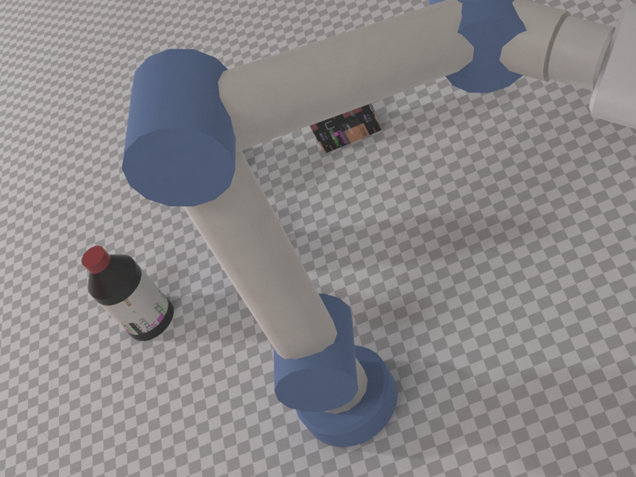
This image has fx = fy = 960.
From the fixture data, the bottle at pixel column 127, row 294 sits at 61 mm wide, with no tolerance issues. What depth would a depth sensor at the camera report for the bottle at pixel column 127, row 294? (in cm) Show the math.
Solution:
Physical span ≈ 6.1 cm (given)
Opposite edges: (105, 309), (144, 272)
Span in pixels = sqrt((144 - 105)^2 + (309 - 272)^2) = 54 px
Distance from the camera = focal length * physical span / span in pixels = 960 * 6.1 / 54 = 108.4 cm
